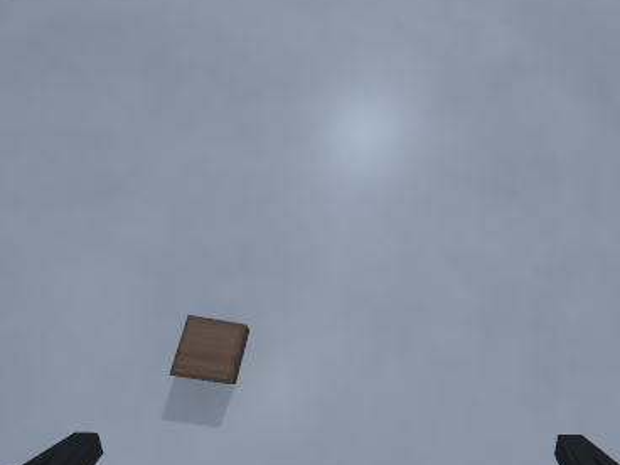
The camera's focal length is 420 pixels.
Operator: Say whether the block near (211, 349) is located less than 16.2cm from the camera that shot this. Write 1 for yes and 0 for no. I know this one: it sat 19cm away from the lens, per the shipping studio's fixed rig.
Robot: 0.
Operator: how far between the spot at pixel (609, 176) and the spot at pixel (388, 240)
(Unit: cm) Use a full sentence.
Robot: A string stretched from the spot at pixel (609, 176) to the spot at pixel (388, 240) would measure 16.8cm.
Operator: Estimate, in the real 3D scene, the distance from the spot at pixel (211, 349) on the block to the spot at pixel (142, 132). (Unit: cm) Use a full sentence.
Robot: The straight-line distance between the spot at pixel (211, 349) on the block and the spot at pixel (142, 132) is 13.2cm.
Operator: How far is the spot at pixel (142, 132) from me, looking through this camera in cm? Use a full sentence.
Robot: Along the camera's viewing axis, the spot at pixel (142, 132) is 25.1cm out.
